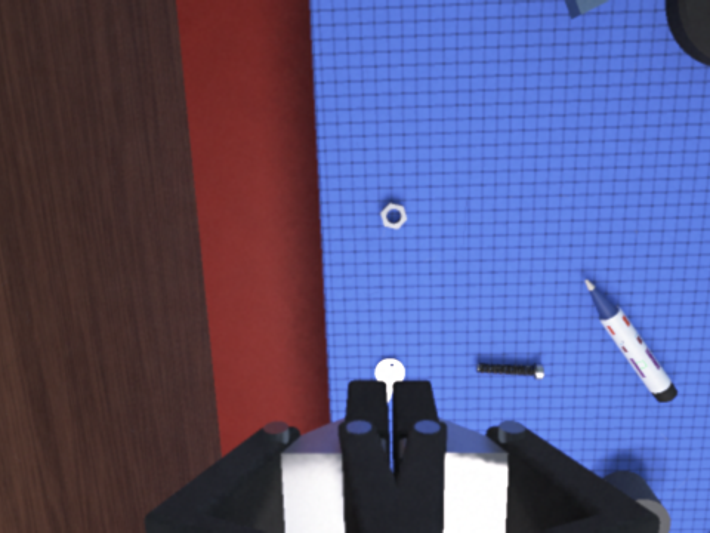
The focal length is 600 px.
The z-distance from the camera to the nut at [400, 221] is 16.2 inches.
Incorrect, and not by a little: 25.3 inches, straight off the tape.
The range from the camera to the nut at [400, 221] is 25.3 inches.
